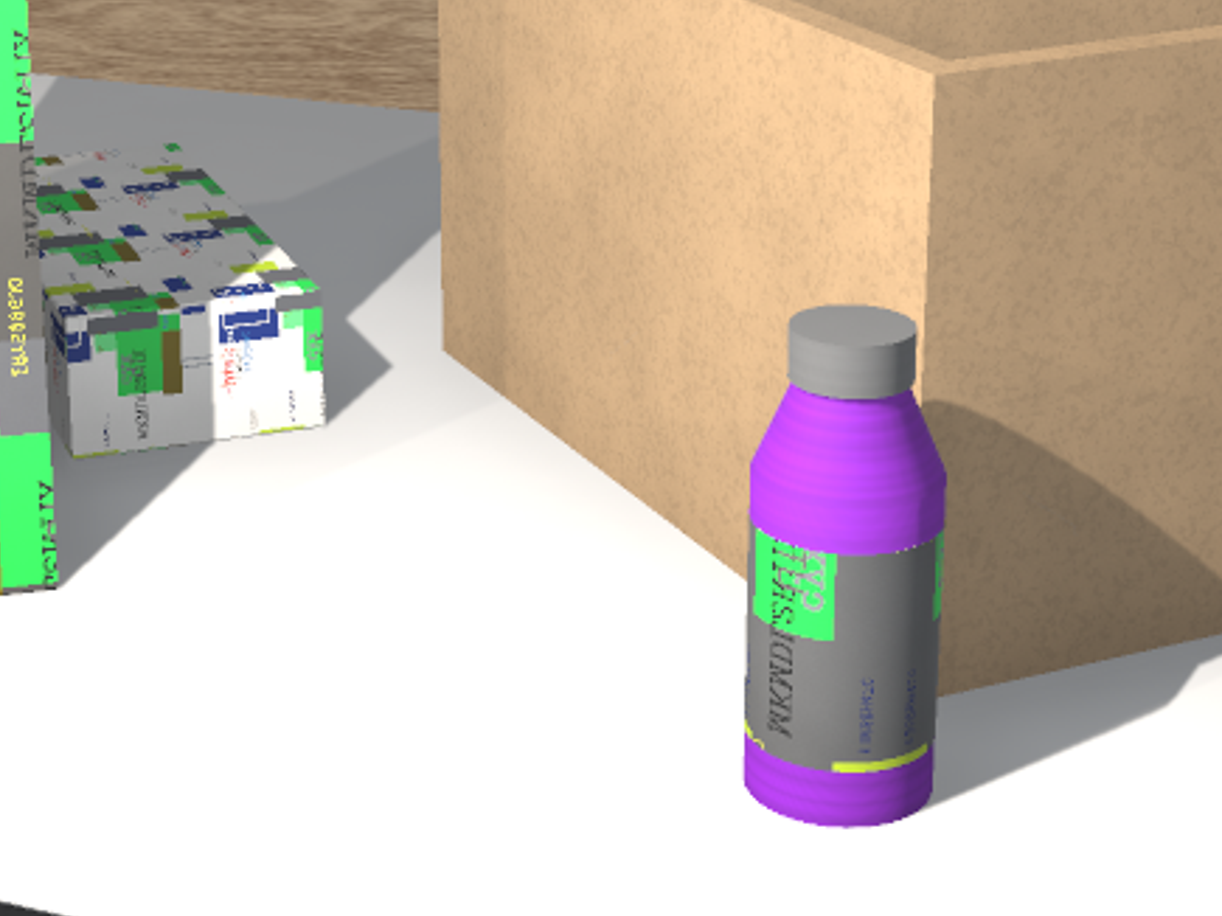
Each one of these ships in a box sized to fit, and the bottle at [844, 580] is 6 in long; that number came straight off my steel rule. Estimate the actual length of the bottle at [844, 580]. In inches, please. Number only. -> 6
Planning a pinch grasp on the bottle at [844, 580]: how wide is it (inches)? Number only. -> 2.2
